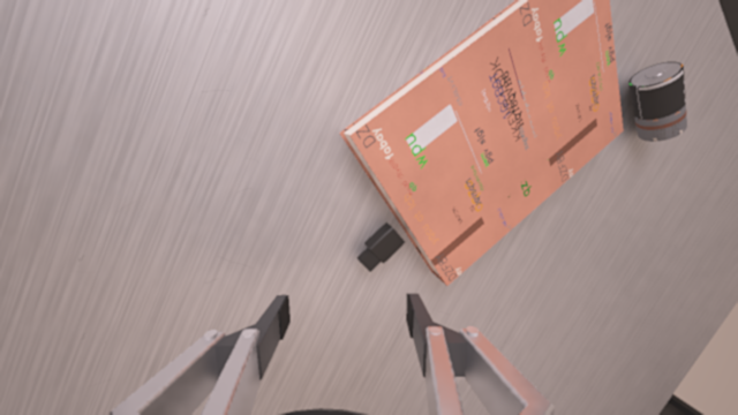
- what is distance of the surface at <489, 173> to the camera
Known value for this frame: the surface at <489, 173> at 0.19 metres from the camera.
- 0.19 metres
